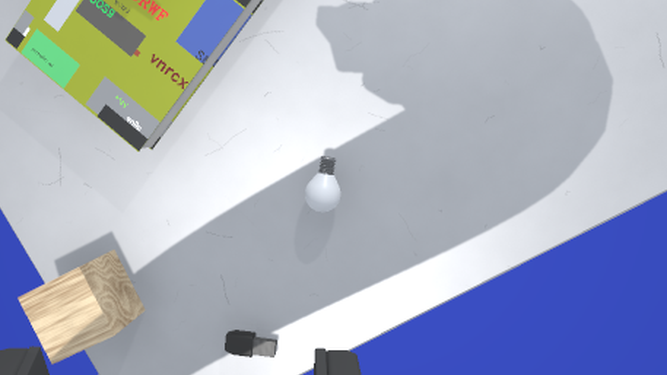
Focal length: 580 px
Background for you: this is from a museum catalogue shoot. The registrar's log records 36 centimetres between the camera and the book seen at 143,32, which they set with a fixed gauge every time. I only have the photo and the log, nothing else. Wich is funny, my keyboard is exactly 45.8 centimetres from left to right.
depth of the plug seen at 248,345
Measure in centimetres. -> The depth is 39.2 centimetres.
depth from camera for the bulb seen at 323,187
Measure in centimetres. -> It's 36.4 centimetres away.
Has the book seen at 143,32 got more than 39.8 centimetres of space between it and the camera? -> No
